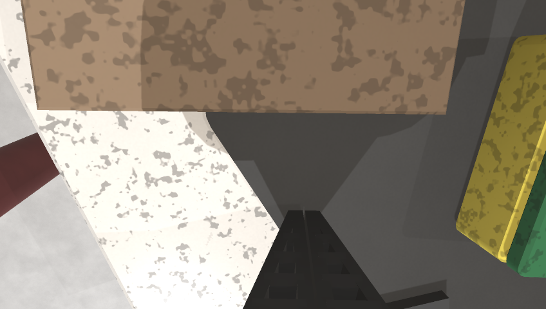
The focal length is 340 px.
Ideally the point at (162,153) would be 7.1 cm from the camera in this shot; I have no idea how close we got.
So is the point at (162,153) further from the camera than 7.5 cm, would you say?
yes
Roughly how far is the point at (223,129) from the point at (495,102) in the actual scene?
8.5 cm
